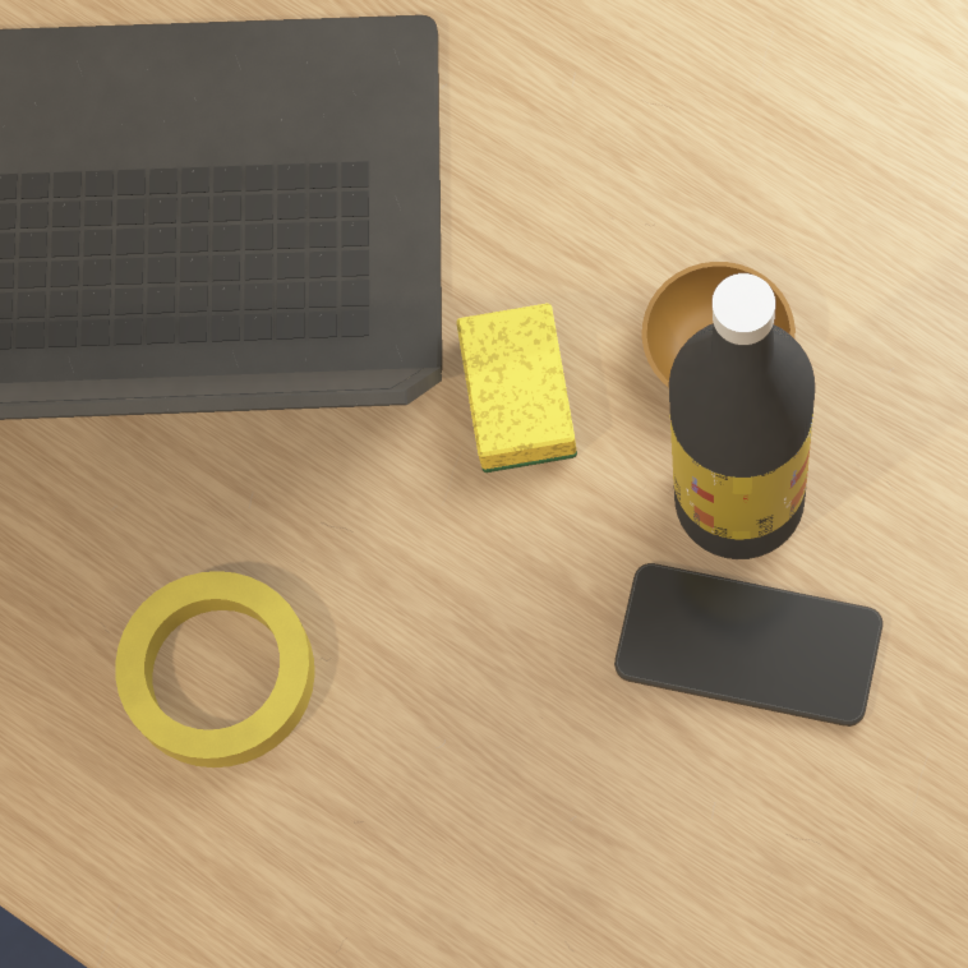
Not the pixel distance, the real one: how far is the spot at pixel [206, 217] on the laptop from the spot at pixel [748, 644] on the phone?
0.41 m

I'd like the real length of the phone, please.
0.14 m

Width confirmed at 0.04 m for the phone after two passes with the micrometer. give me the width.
0.04 m

